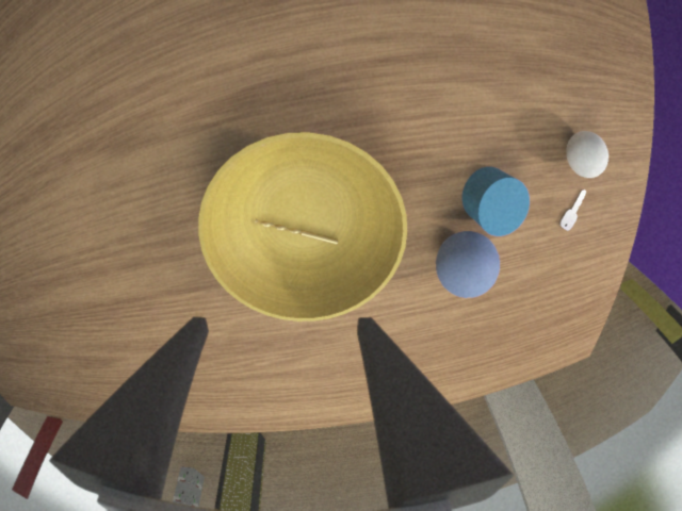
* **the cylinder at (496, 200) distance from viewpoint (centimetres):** 22.6
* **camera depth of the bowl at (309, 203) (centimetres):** 24.6
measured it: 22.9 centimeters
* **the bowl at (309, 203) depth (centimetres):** 22.9
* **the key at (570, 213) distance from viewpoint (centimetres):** 25.1
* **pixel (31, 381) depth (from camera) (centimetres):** 34.1
